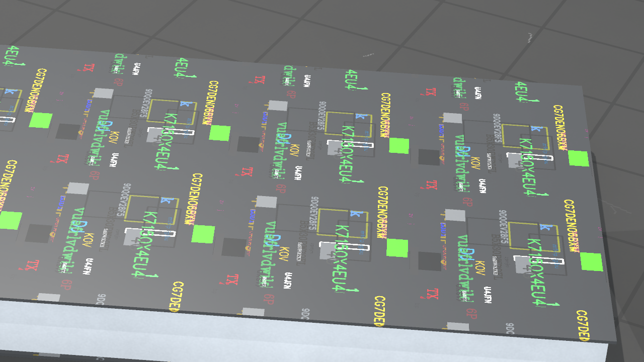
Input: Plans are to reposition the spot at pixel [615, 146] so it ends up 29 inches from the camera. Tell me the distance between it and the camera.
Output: 26.9 inches
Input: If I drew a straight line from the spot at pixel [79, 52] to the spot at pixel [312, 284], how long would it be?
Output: 6 inches
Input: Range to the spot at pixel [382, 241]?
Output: 23.2 inches
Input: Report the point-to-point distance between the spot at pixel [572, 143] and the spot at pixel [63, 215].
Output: 6.6 inches
